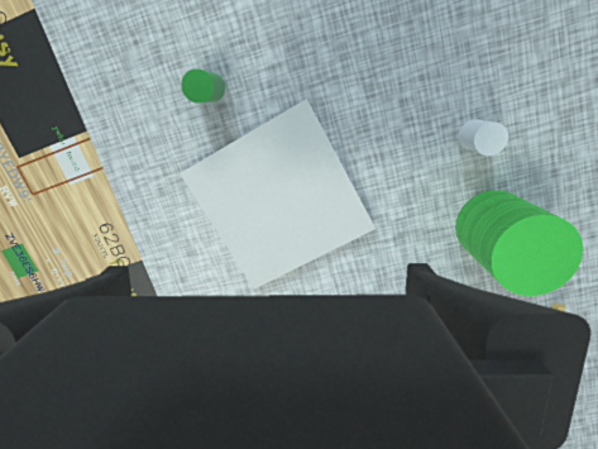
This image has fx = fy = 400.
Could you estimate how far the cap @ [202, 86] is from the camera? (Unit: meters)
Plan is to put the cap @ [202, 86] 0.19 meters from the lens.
~0.194 meters.
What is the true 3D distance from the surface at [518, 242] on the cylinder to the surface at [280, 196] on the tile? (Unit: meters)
~0.124 meters.
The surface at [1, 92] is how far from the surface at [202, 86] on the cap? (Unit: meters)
~0.129 meters.
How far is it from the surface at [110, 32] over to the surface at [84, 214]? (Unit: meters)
~0.109 meters.
